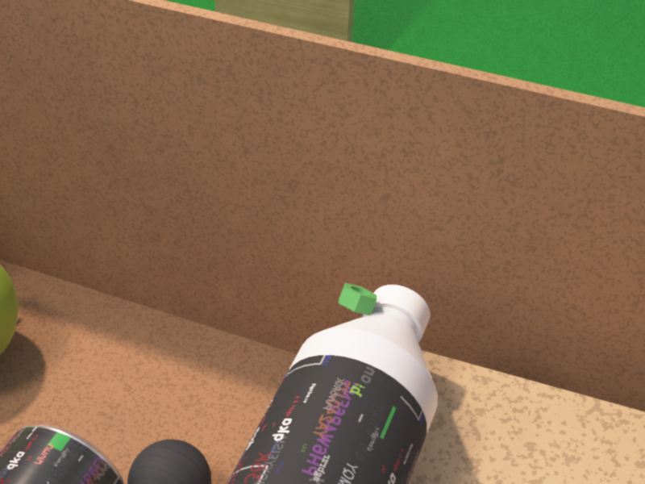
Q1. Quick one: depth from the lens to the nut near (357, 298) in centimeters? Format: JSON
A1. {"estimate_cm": 42.7}

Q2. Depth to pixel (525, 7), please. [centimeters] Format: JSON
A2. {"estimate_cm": 262.8}

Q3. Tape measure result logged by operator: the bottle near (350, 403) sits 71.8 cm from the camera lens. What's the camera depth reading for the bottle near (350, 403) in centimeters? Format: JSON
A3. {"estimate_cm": 71.8}

